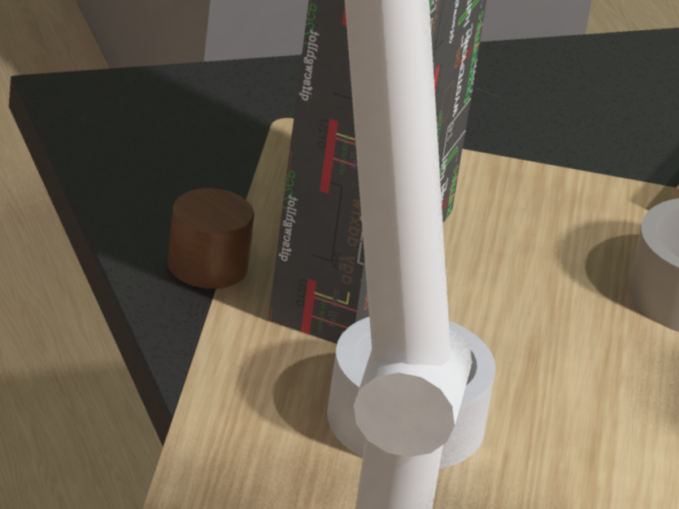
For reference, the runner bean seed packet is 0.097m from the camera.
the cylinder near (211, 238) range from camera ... 2m
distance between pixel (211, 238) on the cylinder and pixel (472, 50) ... 0.2m
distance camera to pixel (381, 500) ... 1.7m
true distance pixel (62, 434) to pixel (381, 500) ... 1.3m
